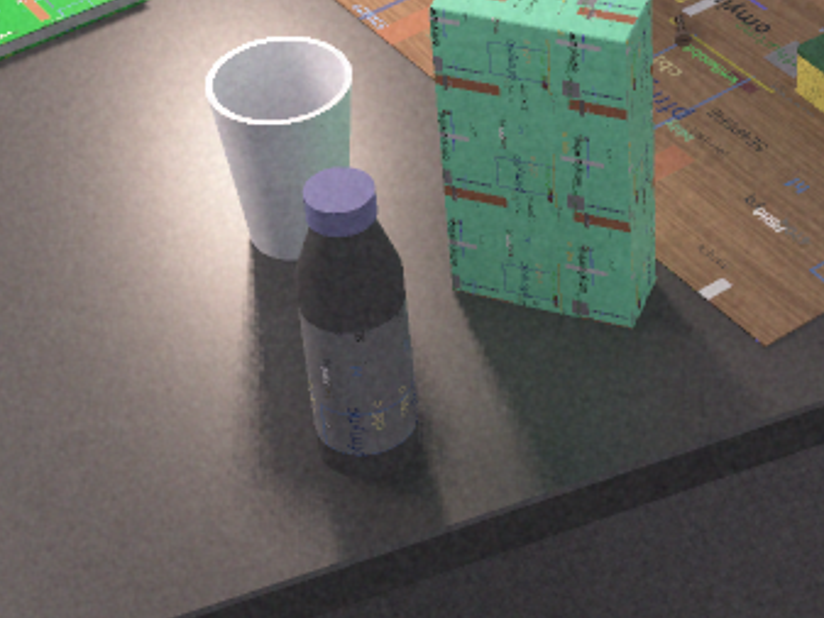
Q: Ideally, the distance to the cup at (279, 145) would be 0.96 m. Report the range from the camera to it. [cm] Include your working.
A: Real size ≈ 5.9 cm
Edge pixels: (223, 149), (348, 149)
Apparent size = 348 - 223 = 125 px
Focal length ≈ 2450 px
Depth = focal length · real size / apparent size = 2450 · 5.9 / 125 = 115.6 cm
